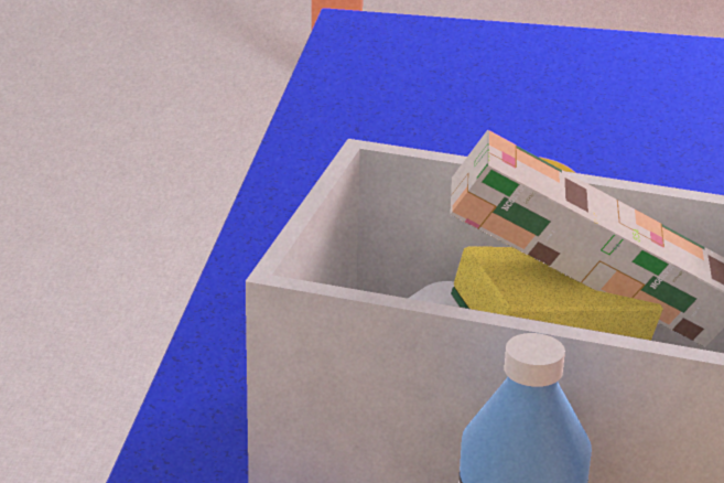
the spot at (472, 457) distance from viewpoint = 842mm
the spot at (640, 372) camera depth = 884mm
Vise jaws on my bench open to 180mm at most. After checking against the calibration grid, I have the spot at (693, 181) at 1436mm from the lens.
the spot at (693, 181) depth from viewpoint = 1436mm
